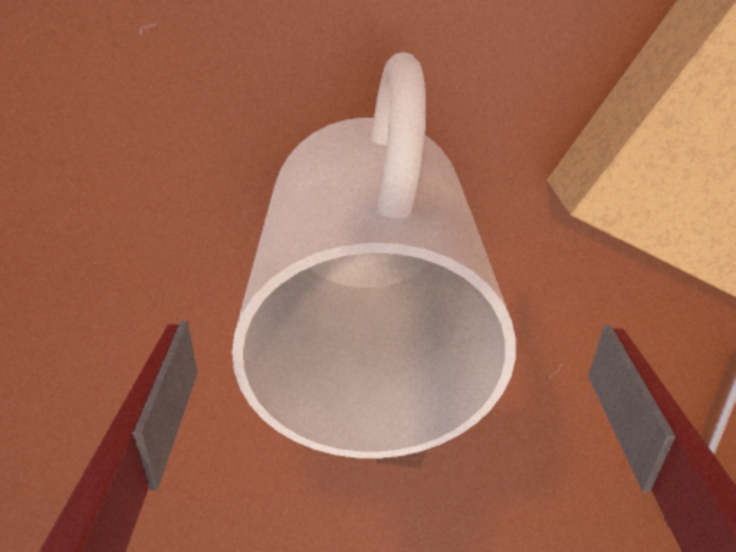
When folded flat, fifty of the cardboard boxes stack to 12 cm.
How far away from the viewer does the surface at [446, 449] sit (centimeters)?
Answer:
~34.7 cm
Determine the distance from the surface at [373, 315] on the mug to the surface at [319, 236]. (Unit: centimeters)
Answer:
~10.5 cm
